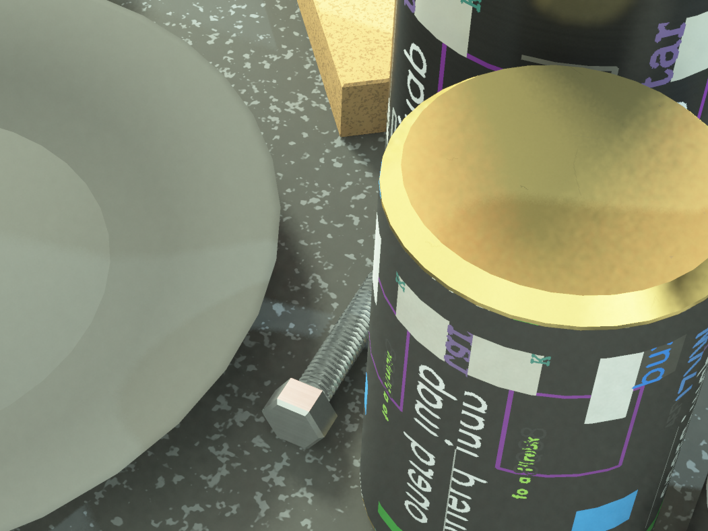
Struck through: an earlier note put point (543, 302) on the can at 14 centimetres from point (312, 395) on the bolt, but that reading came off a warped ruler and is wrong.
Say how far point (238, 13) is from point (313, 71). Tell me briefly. Point (238, 13) and point (313, 71) are 4 centimetres apart.
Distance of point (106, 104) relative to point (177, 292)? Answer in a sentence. The direct distance between point (177, 292) and point (106, 104) works out to 8.3 centimetres.
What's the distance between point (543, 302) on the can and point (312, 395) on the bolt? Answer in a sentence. The vector from point (543, 302) on the can to point (312, 395) on the bolt has a length of 11.3 centimetres.
